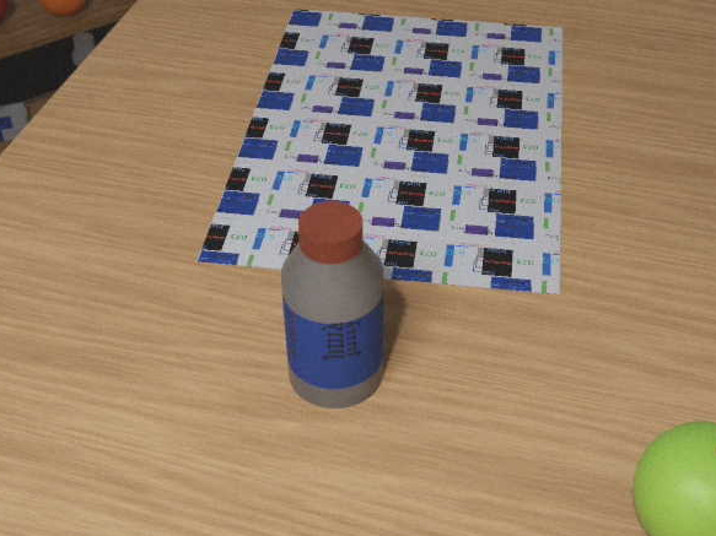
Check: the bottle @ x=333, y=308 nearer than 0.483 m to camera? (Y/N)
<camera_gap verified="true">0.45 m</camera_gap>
Y
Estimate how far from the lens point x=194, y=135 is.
The depth is 0.646 m.
